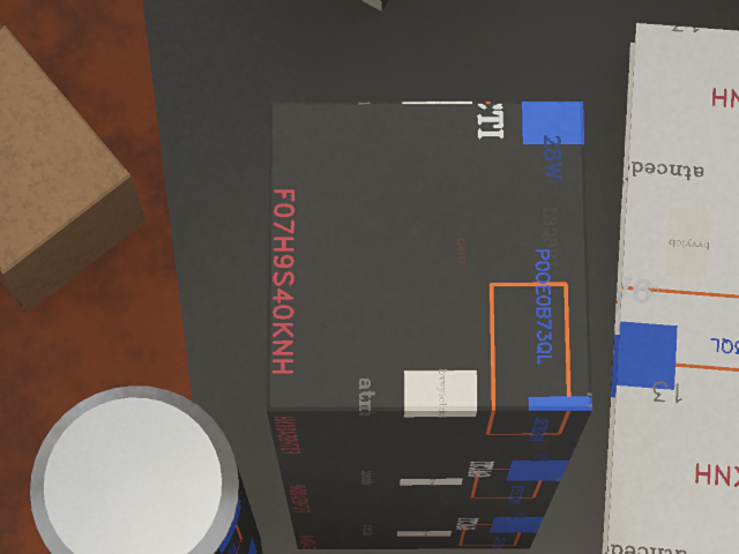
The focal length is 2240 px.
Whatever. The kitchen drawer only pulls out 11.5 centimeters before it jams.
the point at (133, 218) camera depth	71.2 centimeters
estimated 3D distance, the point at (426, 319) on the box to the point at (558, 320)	2.9 centimeters
